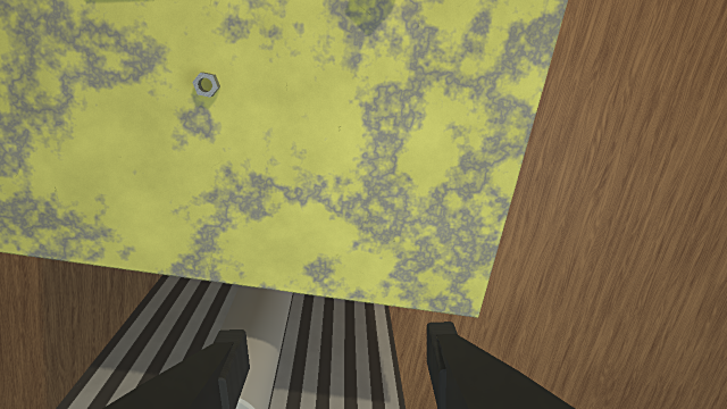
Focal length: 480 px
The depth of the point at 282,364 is 0.874 m.
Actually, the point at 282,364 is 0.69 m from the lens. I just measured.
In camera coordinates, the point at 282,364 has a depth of 0.69 m.
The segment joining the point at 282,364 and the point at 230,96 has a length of 0.464 m.
